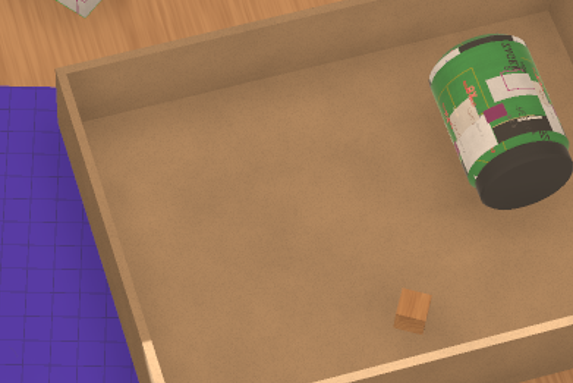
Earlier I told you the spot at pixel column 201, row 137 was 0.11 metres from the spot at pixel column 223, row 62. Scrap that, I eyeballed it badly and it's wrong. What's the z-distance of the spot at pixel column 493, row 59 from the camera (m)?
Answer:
Approx. 1.87 metres
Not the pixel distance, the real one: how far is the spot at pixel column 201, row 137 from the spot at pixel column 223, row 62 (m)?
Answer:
Approx. 0.06 metres
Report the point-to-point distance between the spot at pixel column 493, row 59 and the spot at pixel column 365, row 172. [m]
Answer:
Approx. 0.13 metres
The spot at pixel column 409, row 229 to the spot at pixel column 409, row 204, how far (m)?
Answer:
Approx. 0.02 metres
